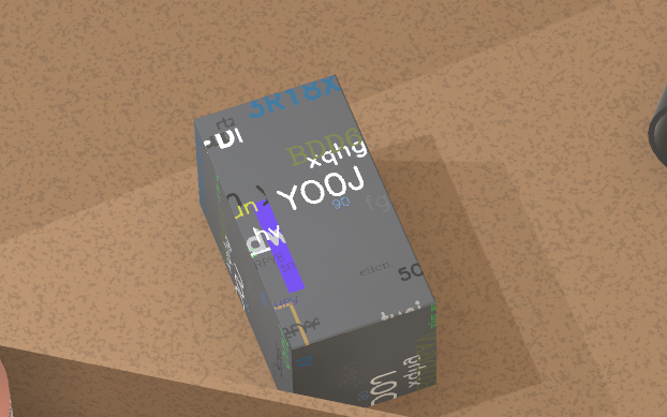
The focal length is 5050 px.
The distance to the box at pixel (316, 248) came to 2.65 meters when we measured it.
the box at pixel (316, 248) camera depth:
2.65 meters.
